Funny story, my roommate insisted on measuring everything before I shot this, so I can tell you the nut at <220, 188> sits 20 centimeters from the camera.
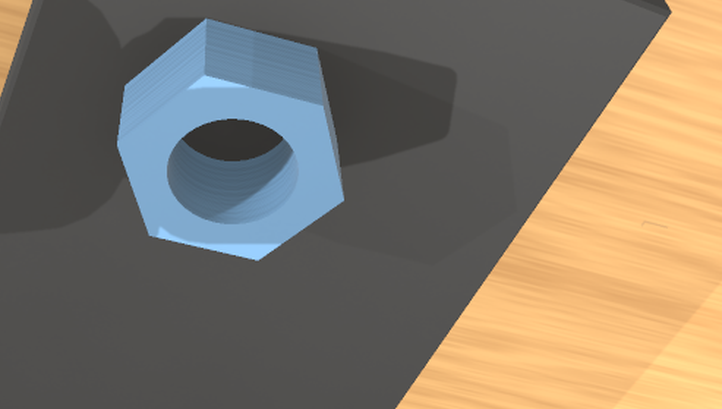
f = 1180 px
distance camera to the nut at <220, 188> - 20 centimeters
